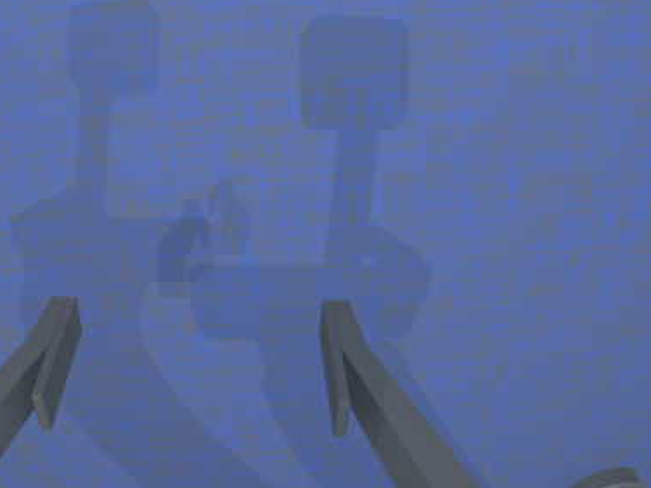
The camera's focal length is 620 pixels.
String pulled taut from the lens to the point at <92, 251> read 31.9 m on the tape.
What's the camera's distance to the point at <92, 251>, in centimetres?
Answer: It looks closer to 31.9 centimeters, so I'd double-check that 31.9 m.
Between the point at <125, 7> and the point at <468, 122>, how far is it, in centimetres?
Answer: 17.4 centimeters
